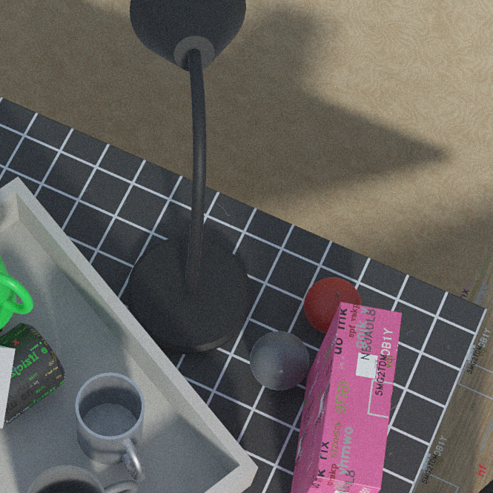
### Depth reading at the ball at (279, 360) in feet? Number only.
4.7

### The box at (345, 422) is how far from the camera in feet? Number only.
4.1

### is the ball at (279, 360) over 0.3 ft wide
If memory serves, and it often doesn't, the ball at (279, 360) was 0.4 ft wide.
no

